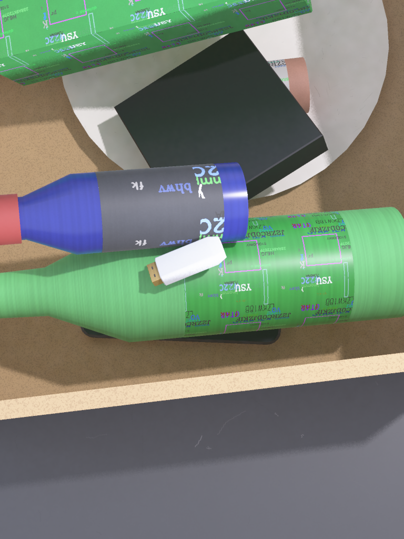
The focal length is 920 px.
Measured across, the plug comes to 1.8 centimeters.
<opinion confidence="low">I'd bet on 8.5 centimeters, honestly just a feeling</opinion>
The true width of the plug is 1.8 centimeters.
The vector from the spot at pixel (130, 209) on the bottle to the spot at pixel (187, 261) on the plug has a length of 4.7 centimeters.
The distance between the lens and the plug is 55.4 centimeters.
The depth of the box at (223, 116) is 64.9 centimeters.
